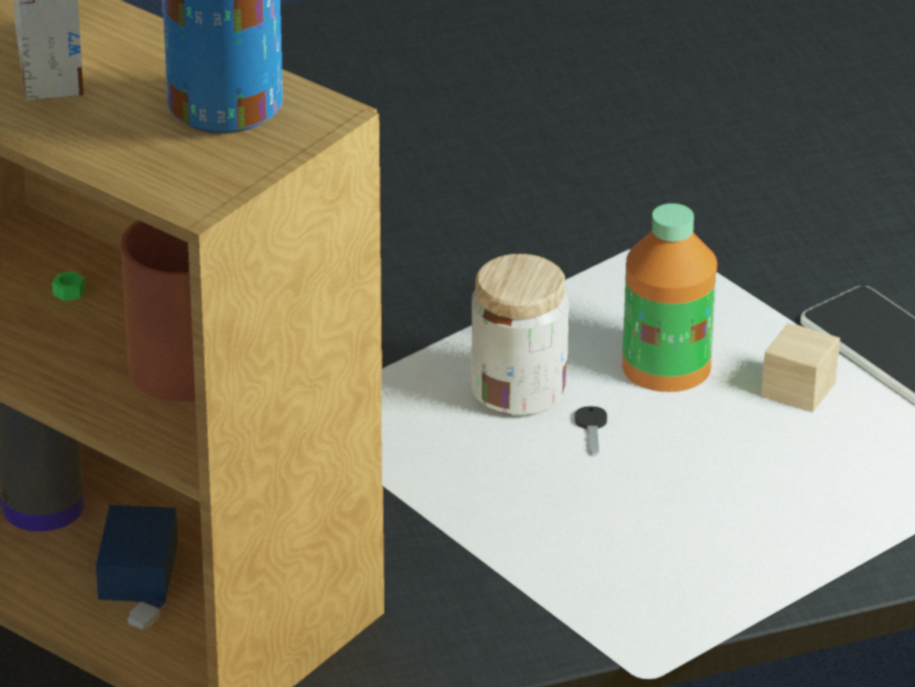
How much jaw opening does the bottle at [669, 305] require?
Approximately 7 centimeters
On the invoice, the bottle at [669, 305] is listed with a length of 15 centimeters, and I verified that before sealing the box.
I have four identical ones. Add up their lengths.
60 centimeters
